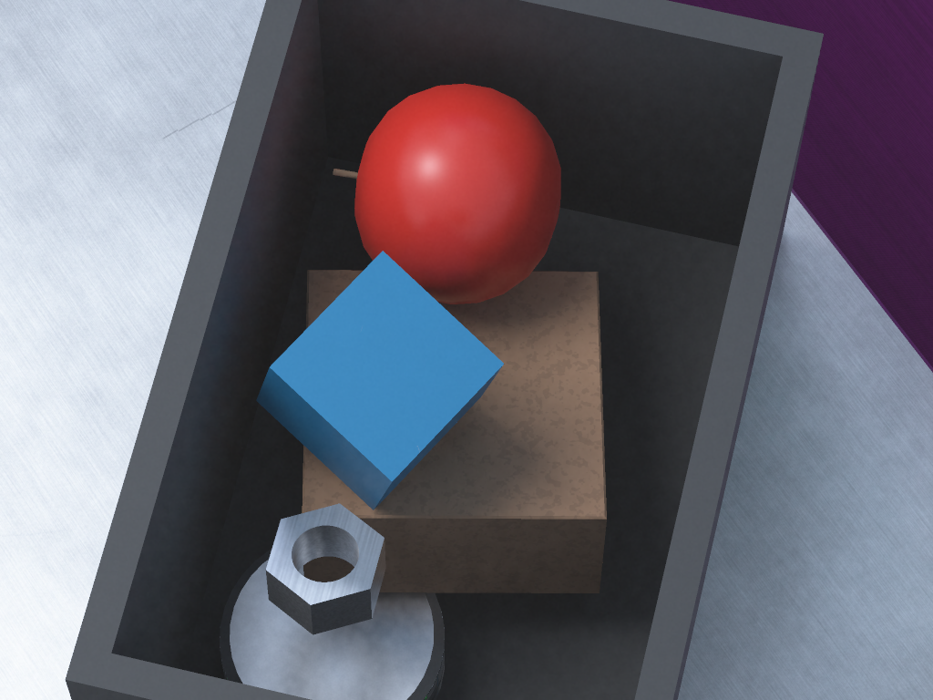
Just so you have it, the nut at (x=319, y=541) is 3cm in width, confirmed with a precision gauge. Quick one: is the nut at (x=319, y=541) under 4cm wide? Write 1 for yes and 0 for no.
1
